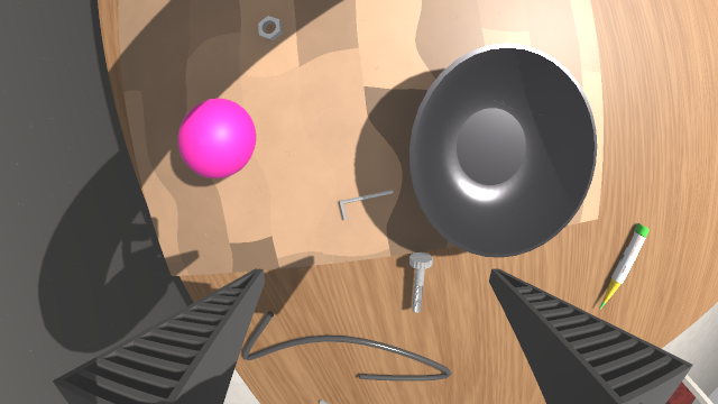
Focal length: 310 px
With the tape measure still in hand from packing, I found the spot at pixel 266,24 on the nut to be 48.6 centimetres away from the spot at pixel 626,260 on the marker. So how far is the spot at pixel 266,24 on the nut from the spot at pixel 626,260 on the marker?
48.6 centimetres.

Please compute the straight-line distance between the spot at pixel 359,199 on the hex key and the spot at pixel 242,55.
Approx. 16.7 centimetres.

